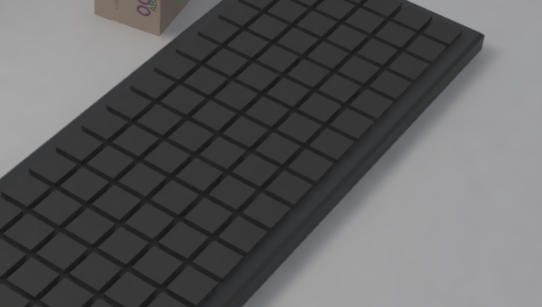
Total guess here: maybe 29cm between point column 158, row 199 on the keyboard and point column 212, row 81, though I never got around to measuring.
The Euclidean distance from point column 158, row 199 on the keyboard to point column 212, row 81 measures 8.9cm.
